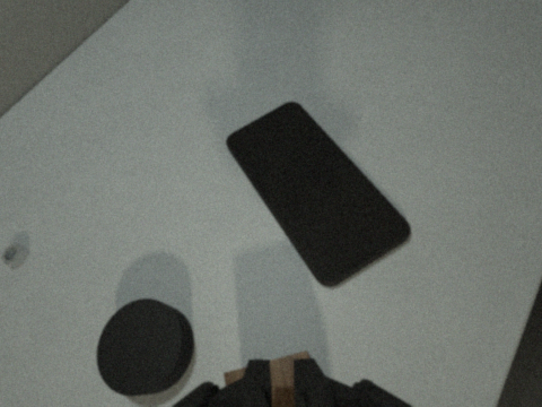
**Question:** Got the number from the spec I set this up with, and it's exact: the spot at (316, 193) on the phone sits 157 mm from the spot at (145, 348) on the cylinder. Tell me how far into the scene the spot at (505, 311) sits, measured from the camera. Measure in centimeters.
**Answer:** That's 21.1 centimetres.

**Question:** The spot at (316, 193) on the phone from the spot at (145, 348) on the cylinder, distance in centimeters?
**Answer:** 15.7 centimetres, as you mentioned.

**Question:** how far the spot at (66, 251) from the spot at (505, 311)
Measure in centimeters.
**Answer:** I get 31.9 centimetres.

